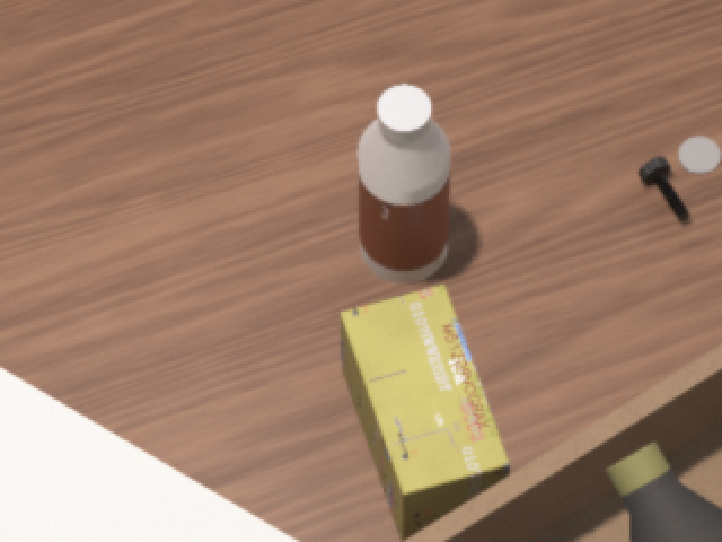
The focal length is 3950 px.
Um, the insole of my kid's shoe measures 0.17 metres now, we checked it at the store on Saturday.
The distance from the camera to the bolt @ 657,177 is 2.3 metres.
